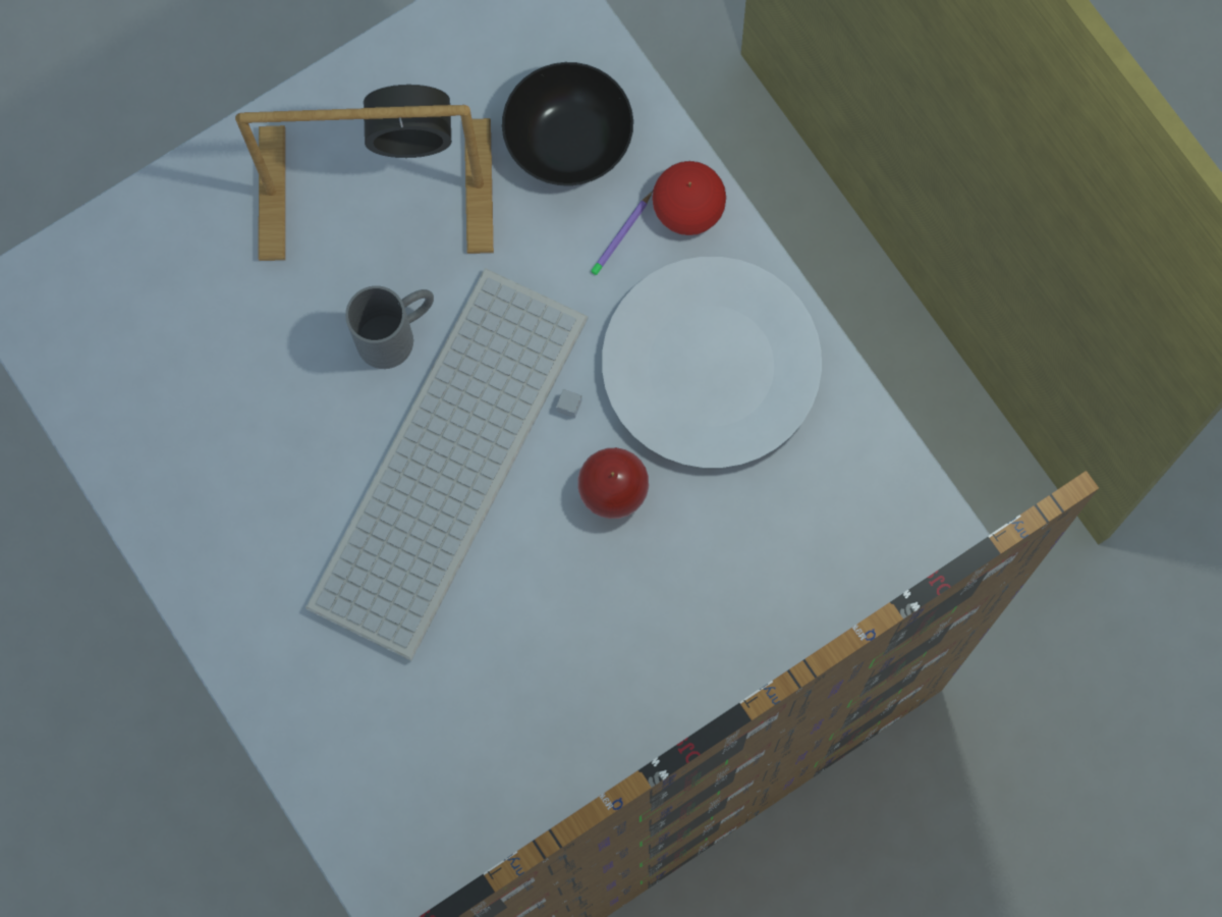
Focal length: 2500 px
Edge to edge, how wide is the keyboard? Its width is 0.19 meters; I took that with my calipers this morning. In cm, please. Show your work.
Actual size = 19.0 cm (from the question)
No estimate is needed, so the answer is 19.0 cm.
